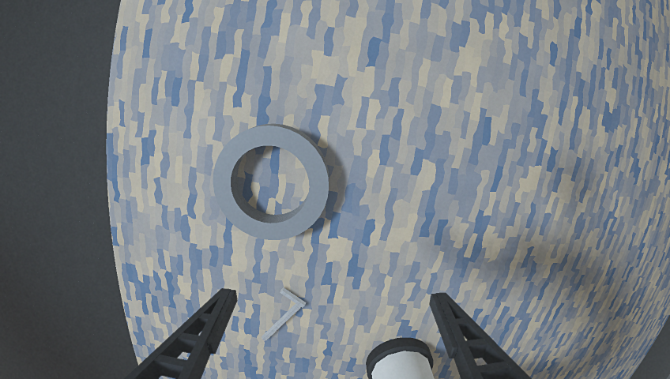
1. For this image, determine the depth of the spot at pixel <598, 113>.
approximately 30.1 cm
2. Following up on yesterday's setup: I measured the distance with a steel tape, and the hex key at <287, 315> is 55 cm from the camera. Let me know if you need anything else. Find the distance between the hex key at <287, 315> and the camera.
55 cm
